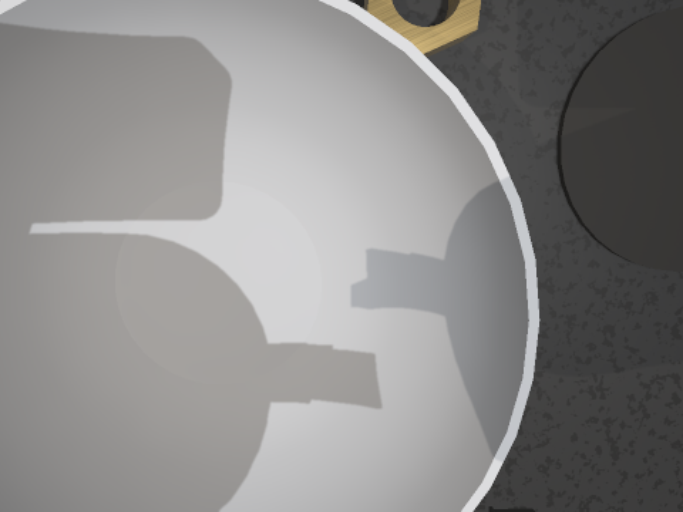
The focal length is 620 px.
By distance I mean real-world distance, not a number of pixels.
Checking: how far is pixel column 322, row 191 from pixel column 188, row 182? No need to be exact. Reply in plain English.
About 2 inches apart.

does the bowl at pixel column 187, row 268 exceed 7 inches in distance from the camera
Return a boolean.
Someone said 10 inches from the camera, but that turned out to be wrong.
true

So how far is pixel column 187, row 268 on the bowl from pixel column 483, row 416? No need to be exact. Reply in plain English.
Roughly 5 inches in a straight line.

